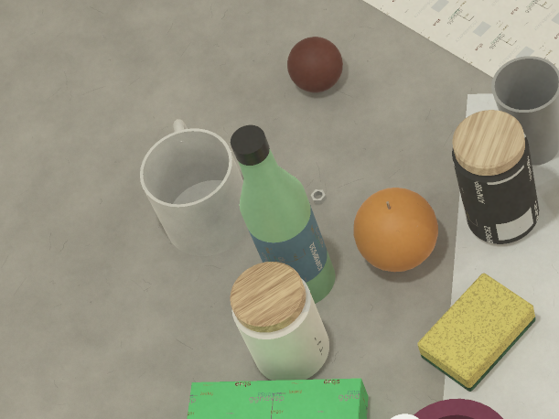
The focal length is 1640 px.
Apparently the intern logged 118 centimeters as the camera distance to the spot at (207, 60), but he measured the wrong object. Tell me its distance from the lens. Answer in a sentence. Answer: It's 174 centimeters away.
